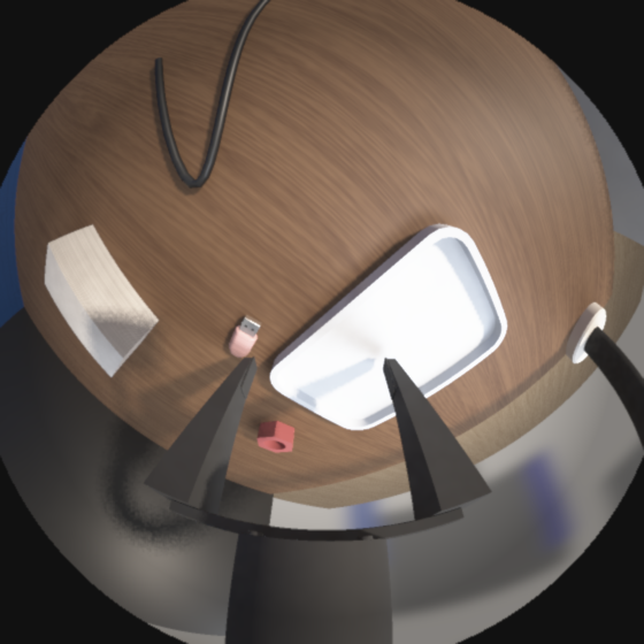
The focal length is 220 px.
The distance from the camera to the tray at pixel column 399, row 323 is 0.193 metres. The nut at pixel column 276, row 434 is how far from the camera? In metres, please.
0.276

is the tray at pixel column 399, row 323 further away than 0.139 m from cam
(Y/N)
Y

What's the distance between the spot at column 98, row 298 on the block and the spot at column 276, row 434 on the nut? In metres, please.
0.283

